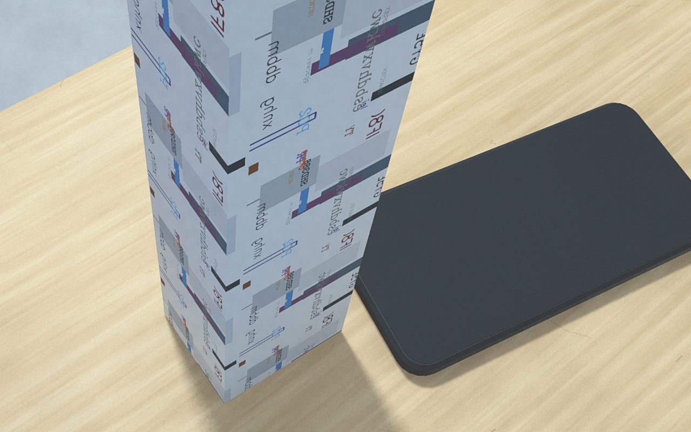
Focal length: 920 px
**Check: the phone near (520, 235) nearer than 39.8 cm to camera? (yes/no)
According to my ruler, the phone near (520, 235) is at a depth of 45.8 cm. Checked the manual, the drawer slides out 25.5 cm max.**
no

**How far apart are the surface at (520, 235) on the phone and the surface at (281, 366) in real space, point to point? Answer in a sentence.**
Measured in 3D, the distance from the surface at (520, 235) on the phone to the surface at (281, 366) is 13.7 cm.

